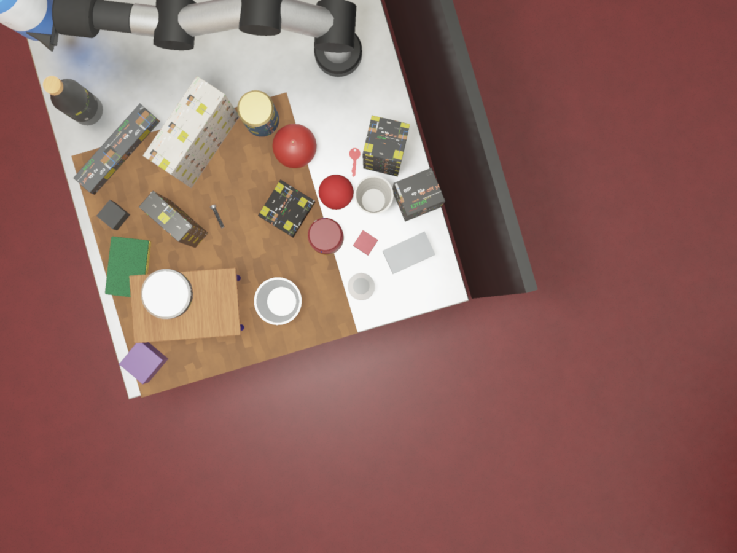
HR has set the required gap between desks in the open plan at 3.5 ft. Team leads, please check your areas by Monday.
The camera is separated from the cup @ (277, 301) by 6.7 ft.
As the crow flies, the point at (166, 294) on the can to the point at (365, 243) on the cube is 1.3 ft.
